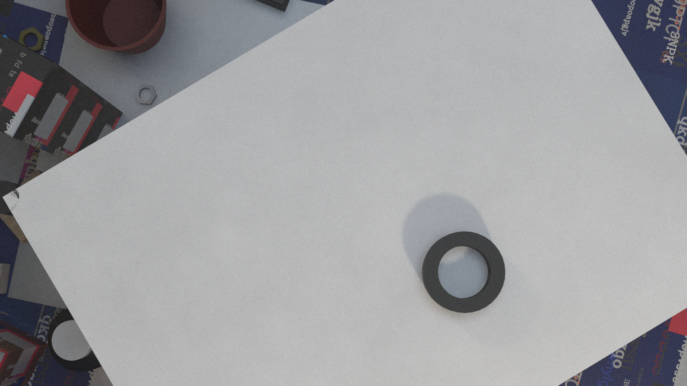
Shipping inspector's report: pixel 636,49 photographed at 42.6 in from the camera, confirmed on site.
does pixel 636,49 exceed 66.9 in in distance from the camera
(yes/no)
No.
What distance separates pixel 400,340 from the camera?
The camera is 31 in from pixel 400,340.
